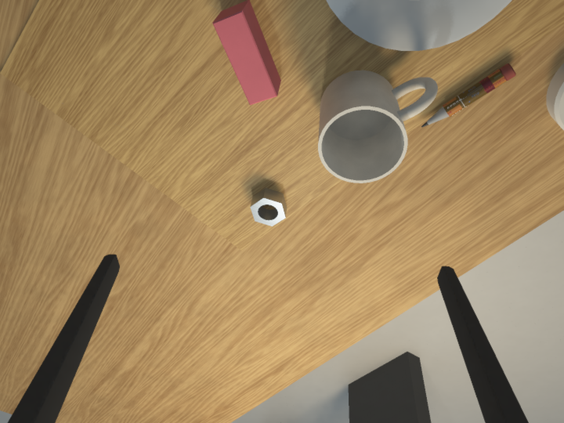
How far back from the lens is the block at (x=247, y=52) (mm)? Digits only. 360
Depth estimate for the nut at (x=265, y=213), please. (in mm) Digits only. 514
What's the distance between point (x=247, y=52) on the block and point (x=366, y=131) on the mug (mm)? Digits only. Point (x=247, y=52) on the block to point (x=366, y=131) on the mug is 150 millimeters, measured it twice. 150
